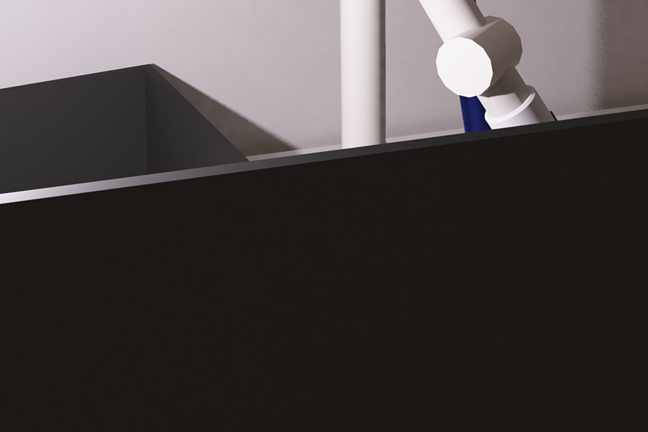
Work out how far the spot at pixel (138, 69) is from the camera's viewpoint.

~3.26 m

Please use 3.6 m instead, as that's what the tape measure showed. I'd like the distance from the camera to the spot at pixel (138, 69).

3.6 m

